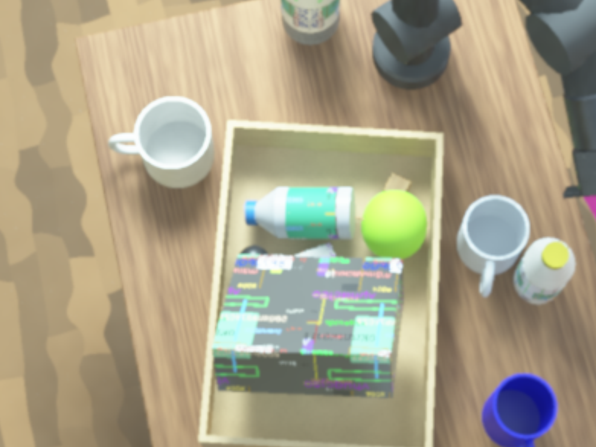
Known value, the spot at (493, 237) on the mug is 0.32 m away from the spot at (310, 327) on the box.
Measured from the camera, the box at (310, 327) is 1.5 m away.
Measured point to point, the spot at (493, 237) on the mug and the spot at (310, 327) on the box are 0.32 m apart.
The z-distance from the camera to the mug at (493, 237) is 1.71 m.
